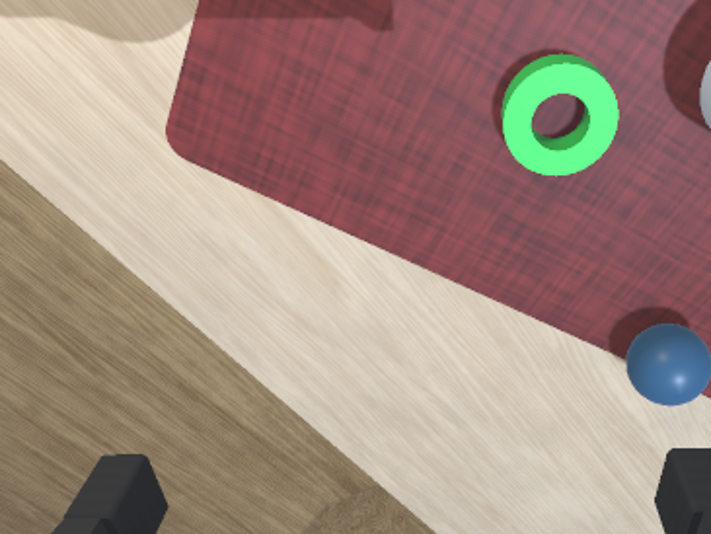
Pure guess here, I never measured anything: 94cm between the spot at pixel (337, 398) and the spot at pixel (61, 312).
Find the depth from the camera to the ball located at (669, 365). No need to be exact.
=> Around 36cm.
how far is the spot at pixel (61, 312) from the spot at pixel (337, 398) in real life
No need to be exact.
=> approx 115cm
